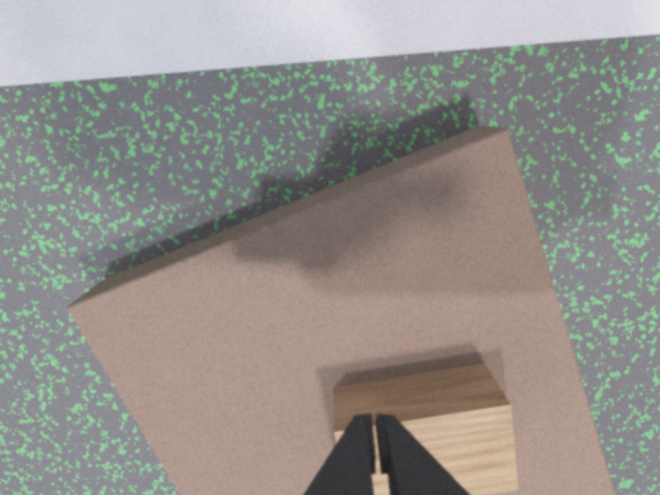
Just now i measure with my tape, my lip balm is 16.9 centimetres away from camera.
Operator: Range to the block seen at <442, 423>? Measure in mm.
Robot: 164 millimeters
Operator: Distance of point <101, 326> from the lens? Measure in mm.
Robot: 184 millimeters
